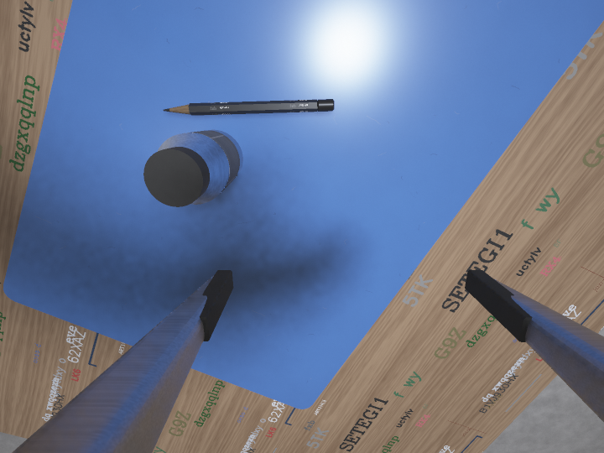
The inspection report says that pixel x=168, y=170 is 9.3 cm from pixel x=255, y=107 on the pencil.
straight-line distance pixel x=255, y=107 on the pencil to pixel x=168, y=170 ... 9.3 cm.
